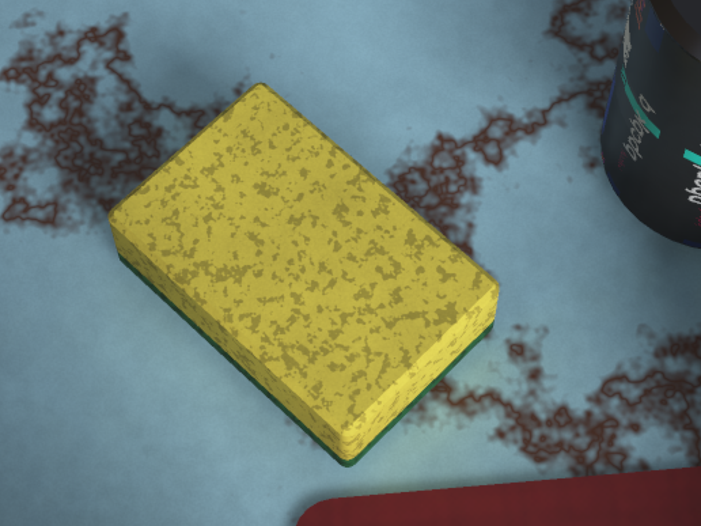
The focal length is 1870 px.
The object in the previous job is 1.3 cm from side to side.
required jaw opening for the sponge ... 7.1 cm
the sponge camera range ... 56.1 cm
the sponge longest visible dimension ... 10.6 cm
